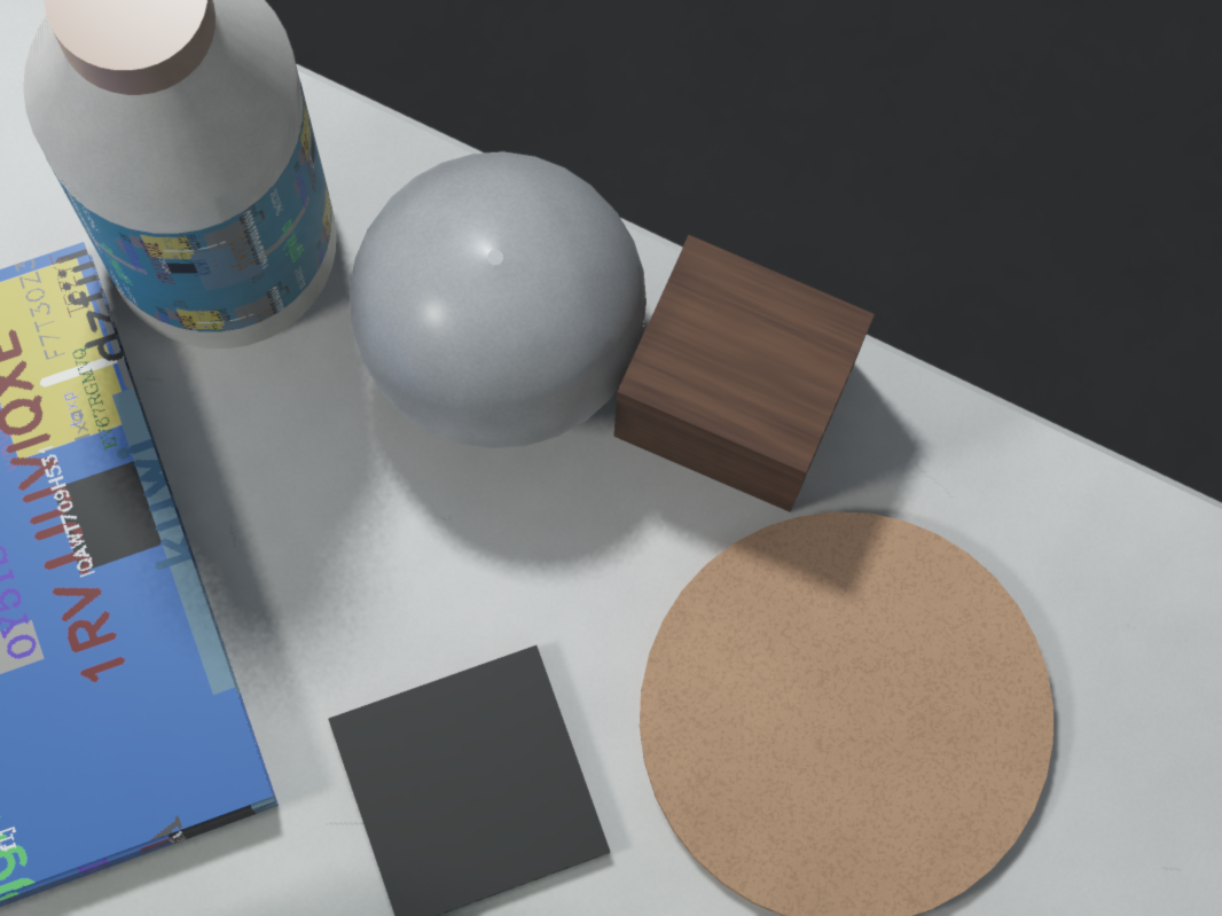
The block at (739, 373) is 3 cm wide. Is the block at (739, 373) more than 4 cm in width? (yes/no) no
